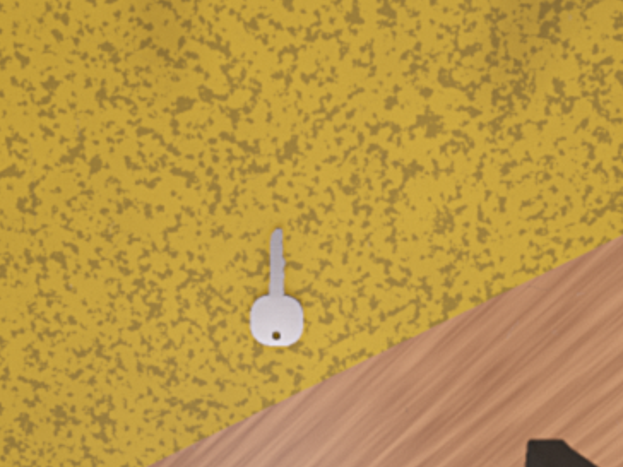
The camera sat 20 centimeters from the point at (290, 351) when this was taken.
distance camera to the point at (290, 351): 20 centimeters
